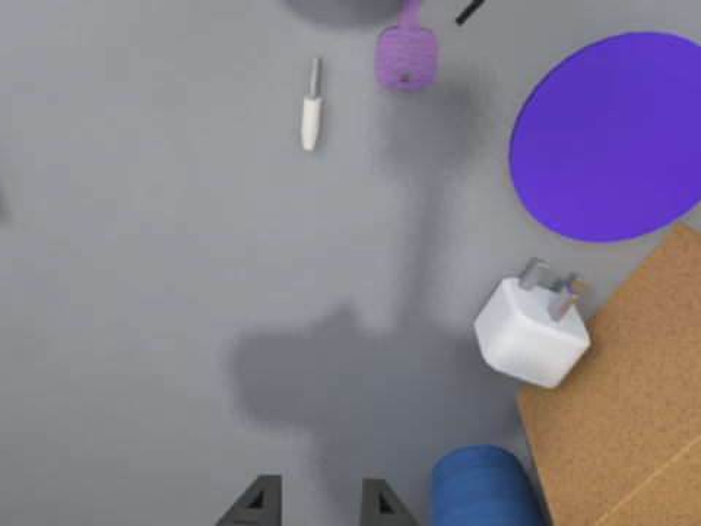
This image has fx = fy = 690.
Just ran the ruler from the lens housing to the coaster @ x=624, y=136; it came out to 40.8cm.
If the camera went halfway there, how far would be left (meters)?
It works out to 0.204 m.

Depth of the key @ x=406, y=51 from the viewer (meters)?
0.381 m from the camera.

